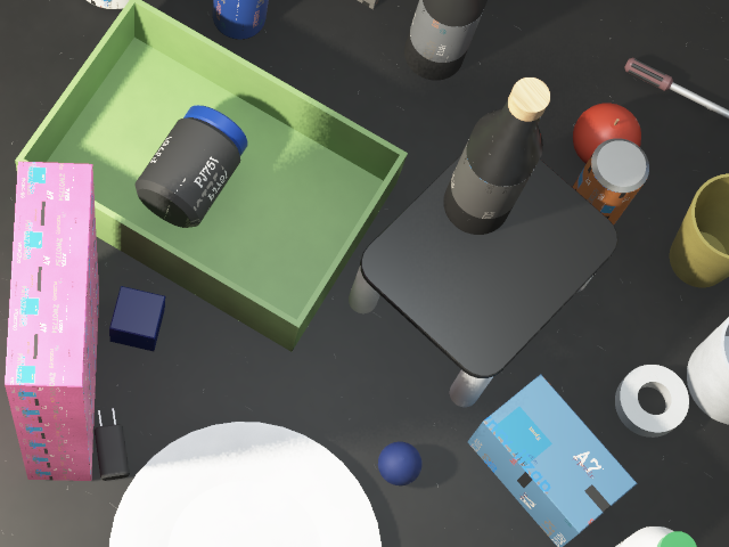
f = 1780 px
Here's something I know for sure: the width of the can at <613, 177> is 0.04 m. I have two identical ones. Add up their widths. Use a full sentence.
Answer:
Going by the figure you gave, it's 0.08 m.
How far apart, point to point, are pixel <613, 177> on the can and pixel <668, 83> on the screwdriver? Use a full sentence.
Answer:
A string stretched from pixel <613, 177> on the can to pixel <668, 83> on the screwdriver would measure 0.17 m.
